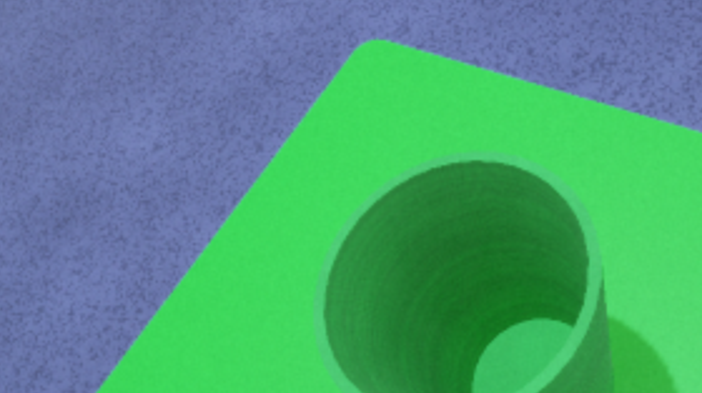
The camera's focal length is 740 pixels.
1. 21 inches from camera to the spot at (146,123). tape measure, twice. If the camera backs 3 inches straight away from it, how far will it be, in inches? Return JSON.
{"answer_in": 24}
